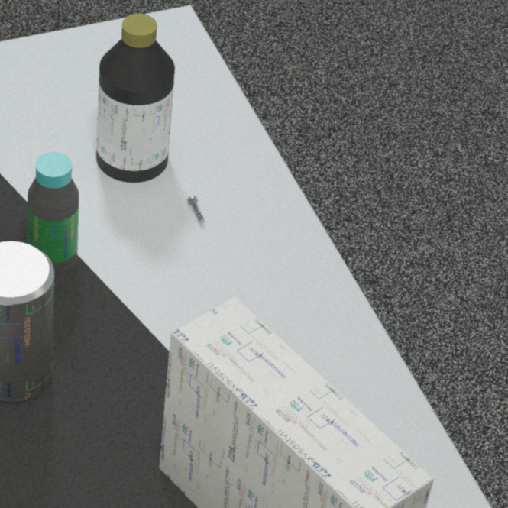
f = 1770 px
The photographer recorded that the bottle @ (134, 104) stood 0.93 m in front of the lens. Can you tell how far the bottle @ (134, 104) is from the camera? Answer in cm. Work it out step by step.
Distance = 93.0 cm (as stated)
So the depth is 93.0 cm.
